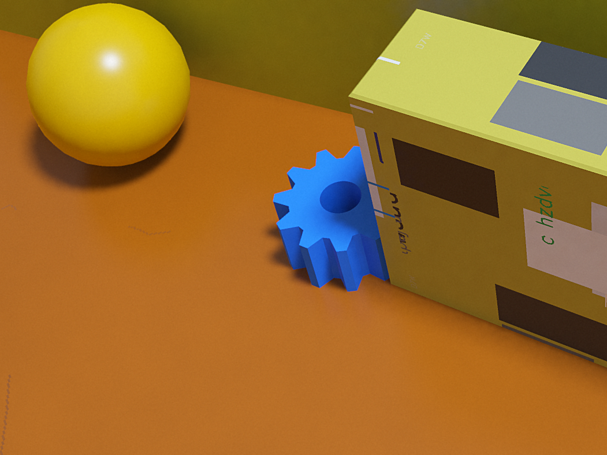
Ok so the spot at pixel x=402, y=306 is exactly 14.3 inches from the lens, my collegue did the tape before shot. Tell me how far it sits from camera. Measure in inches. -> 14.3 inches
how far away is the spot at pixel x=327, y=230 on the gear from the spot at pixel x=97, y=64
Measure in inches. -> approximately 3.7 inches
